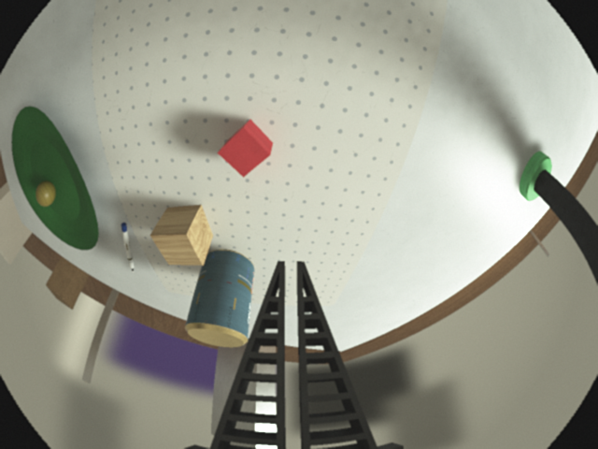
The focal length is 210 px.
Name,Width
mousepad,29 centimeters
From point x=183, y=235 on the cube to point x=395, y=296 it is 39.2 centimeters.
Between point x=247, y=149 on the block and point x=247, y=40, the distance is 9 centimeters.
